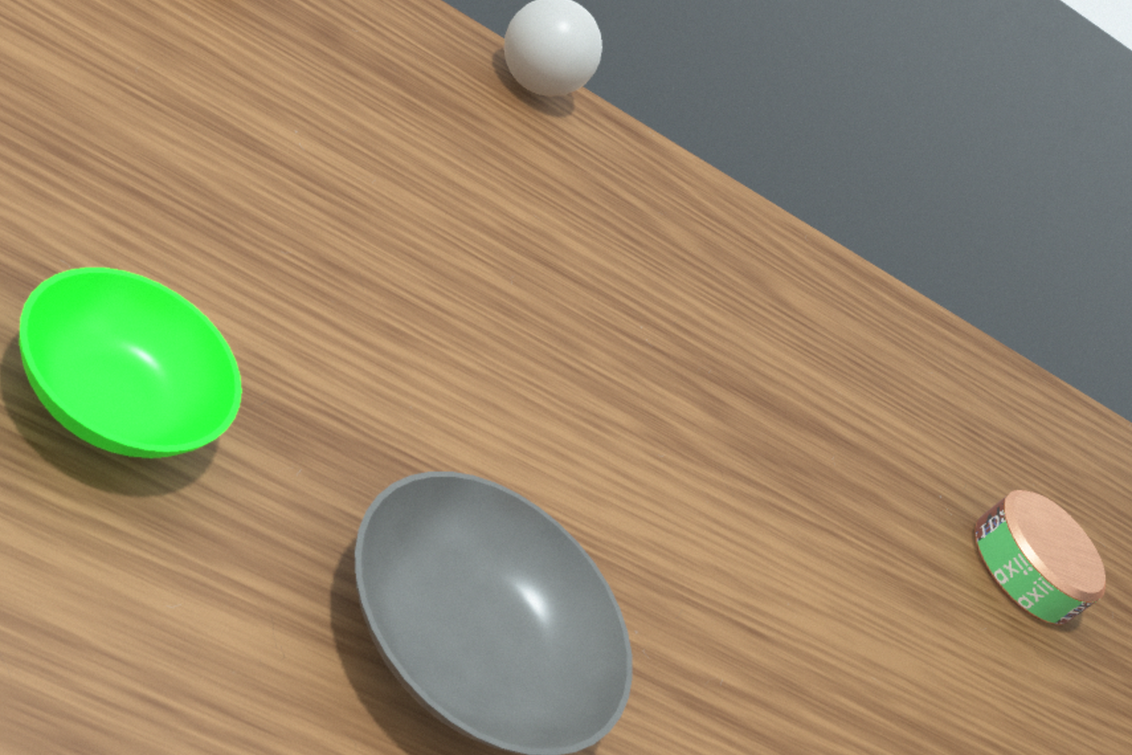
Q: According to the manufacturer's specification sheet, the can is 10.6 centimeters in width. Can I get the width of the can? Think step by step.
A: Real size = 10.6 cm (from the question)
So the width is 10.6 cm.
